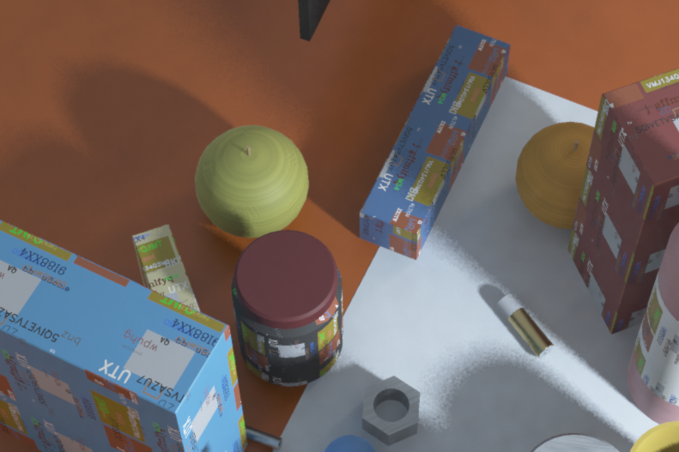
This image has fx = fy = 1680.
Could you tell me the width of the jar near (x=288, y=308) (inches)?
3

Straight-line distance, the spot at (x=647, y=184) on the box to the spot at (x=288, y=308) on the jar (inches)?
10

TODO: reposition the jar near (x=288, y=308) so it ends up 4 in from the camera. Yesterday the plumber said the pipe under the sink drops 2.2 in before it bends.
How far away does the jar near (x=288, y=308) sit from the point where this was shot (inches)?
43

